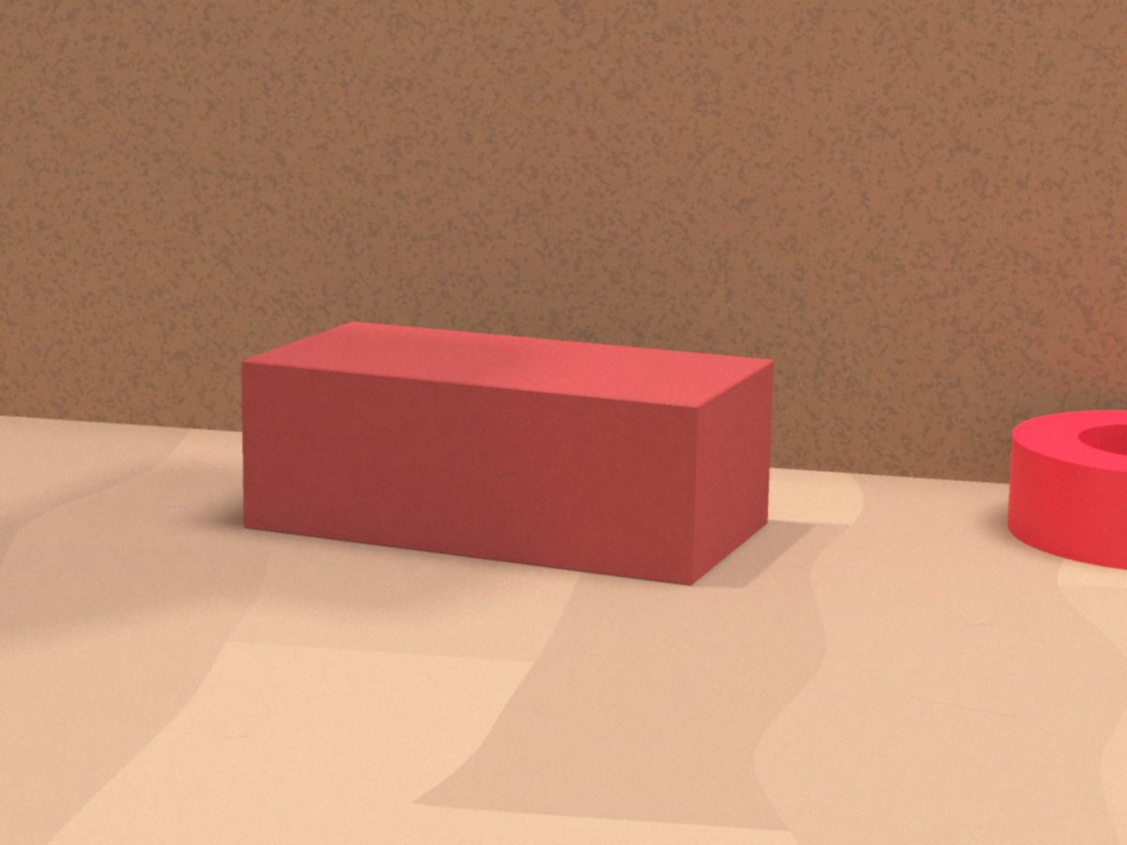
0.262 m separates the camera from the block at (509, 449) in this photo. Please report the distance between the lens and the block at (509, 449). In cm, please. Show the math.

Distance ≈ 26.2 cm (given)
No estimate is needed, so the answer is 26.2 cm.
